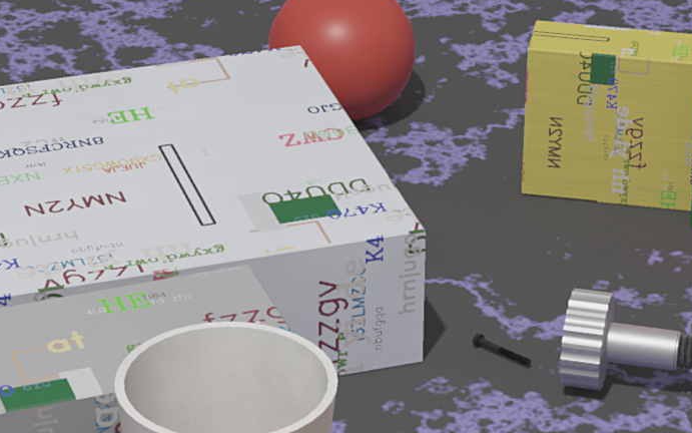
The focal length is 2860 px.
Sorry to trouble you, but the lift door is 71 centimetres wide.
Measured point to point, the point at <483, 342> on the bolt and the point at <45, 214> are 18.2 centimetres apart.
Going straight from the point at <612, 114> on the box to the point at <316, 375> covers 31.4 centimetres.
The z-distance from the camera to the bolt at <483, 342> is 114.8 centimetres.
